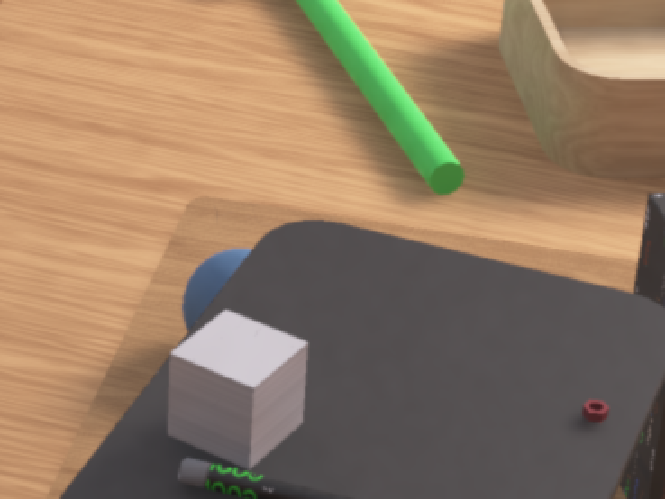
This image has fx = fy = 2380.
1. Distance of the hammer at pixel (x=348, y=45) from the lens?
1.686 metres
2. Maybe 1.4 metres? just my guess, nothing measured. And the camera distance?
1.686 metres
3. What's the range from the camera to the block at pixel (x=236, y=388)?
0.959 metres
